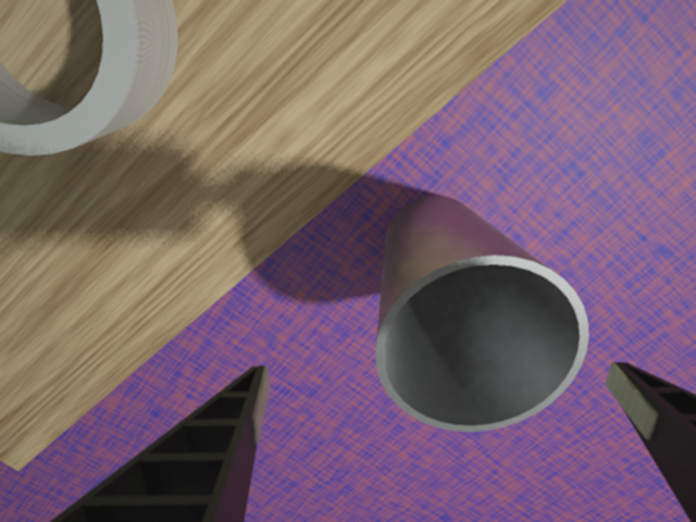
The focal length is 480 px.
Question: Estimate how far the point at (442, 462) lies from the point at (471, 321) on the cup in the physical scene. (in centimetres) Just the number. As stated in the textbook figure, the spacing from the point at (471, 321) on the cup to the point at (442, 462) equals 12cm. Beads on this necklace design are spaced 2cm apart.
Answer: 12

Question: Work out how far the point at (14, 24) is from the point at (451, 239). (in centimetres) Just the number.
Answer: 17.4

